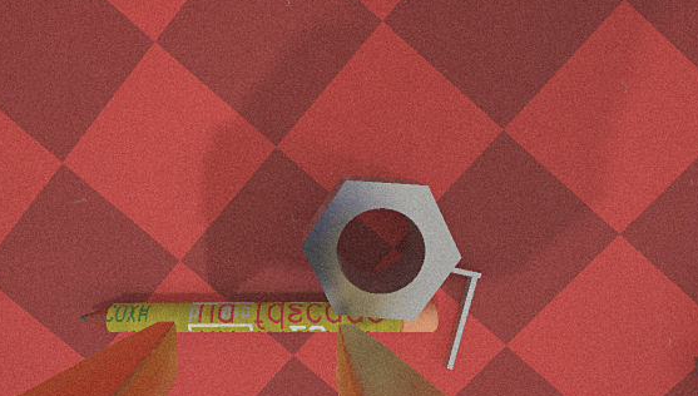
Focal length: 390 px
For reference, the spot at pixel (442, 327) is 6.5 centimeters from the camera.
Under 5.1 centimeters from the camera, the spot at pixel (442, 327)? no
